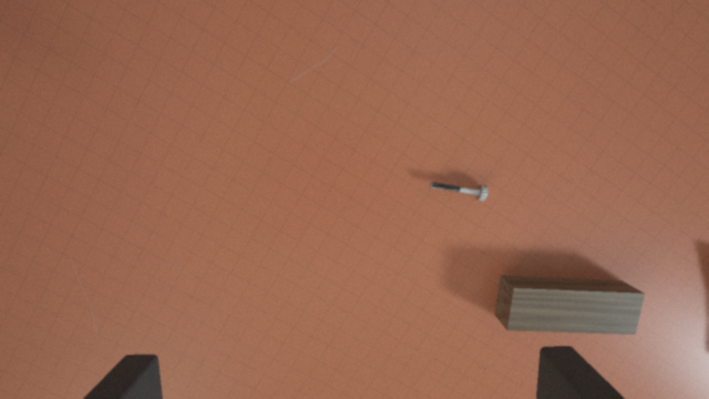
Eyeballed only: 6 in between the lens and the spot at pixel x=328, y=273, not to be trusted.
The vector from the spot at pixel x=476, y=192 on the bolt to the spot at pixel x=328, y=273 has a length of 3 in.
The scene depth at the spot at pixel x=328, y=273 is 7 in.
